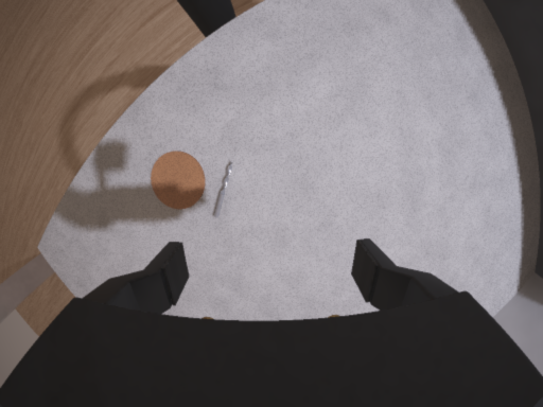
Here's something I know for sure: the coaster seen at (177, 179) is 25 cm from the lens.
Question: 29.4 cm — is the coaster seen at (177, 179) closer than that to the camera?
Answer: Yes

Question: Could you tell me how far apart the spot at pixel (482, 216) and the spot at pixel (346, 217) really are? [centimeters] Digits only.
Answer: 25.5

